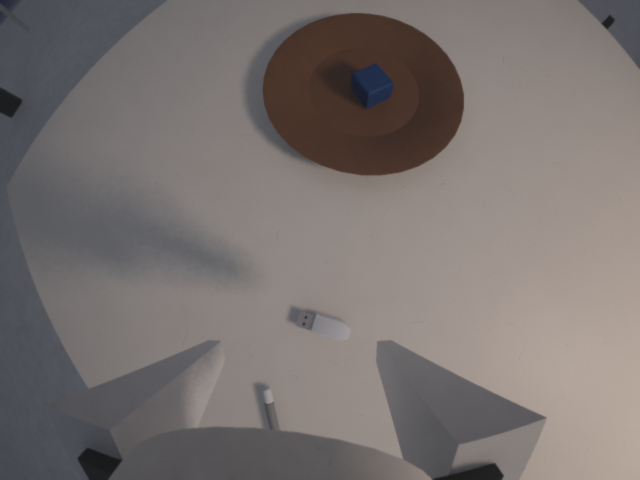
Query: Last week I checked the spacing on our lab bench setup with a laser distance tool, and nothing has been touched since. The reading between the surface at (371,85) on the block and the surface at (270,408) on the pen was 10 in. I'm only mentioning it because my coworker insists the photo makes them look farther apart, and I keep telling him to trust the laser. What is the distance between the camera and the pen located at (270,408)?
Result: 7.9 in.
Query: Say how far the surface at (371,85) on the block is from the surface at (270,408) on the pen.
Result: 10 in.
